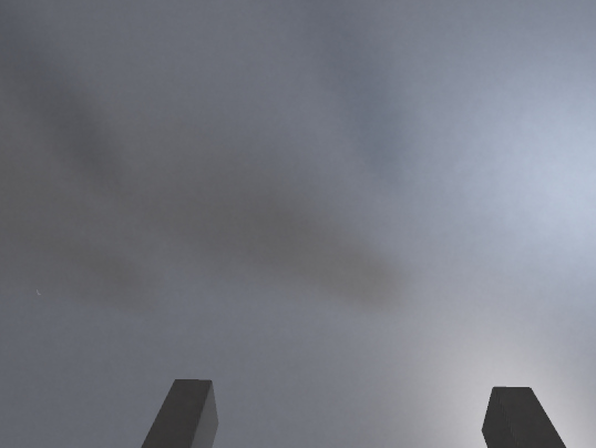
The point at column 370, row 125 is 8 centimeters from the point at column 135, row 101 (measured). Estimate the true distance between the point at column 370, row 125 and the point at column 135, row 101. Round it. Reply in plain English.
The vector from the point at column 370, row 125 to the point at column 135, row 101 has a length of 8 centimeters.

